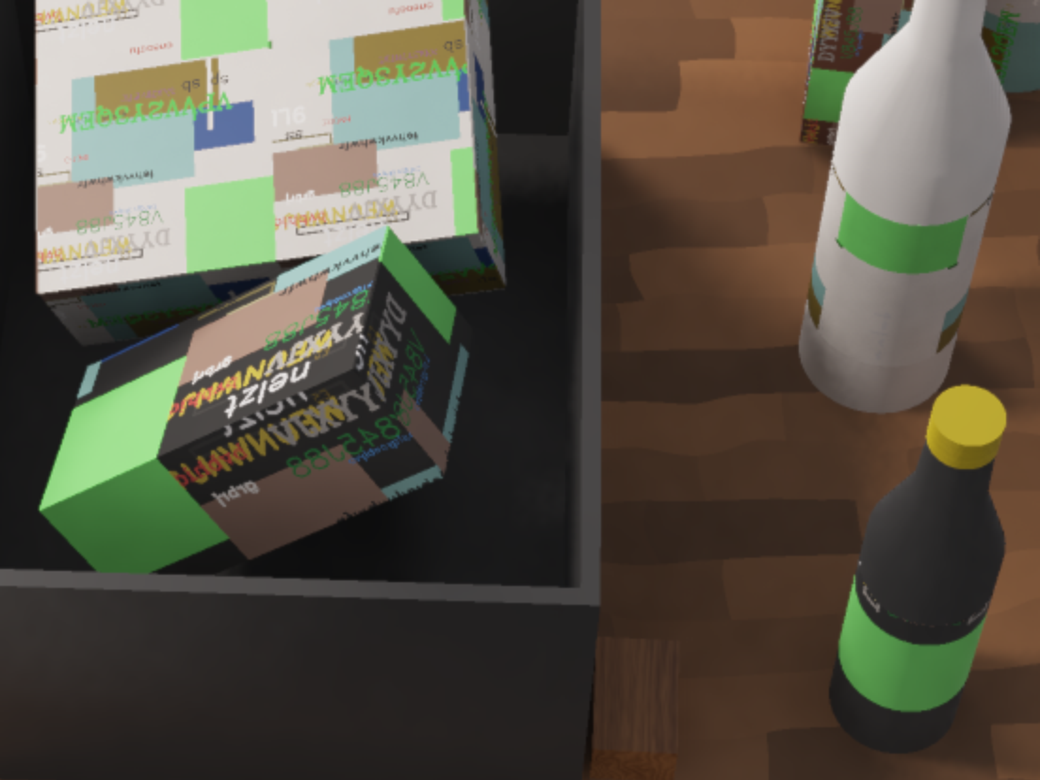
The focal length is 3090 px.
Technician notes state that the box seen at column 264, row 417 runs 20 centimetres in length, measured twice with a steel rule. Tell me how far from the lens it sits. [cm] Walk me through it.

Physical size ≈ 20.0 cm (given)
Endpoints: (52, 523), (467, 325)
Apparent size = sqrt((467 - 52)^2 + (523 - 325)^2) = 460 px
Distance = focal length * physical size / apparent size = 3090 * 20.0 / 460 = 134.3 cm
